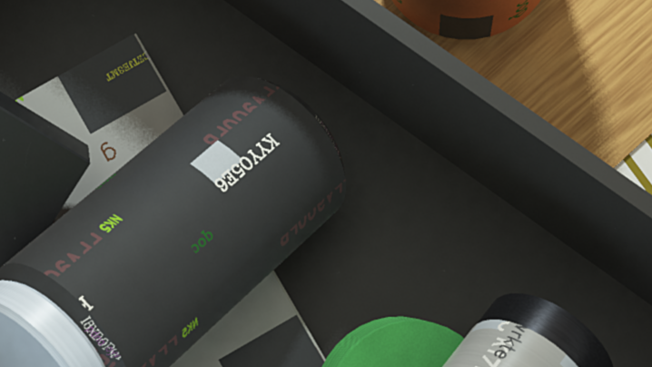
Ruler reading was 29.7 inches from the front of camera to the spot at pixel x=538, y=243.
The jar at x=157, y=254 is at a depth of 25.8 inches.
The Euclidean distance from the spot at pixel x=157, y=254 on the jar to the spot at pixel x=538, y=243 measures 7.1 inches.
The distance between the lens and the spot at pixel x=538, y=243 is 29.7 inches.
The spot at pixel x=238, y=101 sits 27.7 inches from the camera.
